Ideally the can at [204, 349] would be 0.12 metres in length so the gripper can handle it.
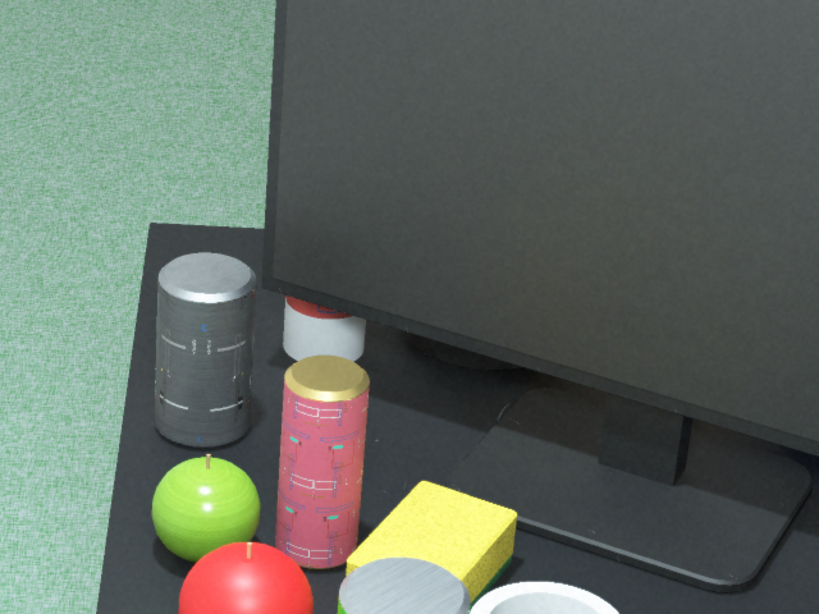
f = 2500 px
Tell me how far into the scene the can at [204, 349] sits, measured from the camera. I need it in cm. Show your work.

Actual size ≈ 13.3 cm
Endpoints: (202, 448), (208, 254)
Size in pixels = sqrt((208 - 202)^2 + (448 - 254)^2) = 194 px
Depth = focal length * actual size / size in pixels = 2500 * 13.3 / 194 = 171.4 cm
